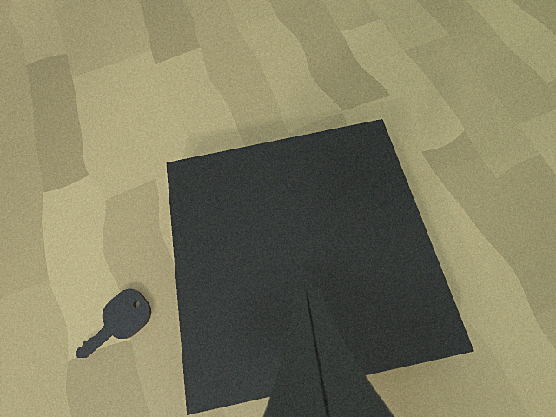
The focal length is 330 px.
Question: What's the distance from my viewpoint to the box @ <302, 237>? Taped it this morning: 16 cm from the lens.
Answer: 16 cm.

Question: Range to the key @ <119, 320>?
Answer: ~16.5 cm.

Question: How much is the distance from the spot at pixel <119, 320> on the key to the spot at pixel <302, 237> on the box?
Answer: ~10 cm.

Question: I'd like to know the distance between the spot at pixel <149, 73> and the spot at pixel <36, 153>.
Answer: ~8.9 cm.

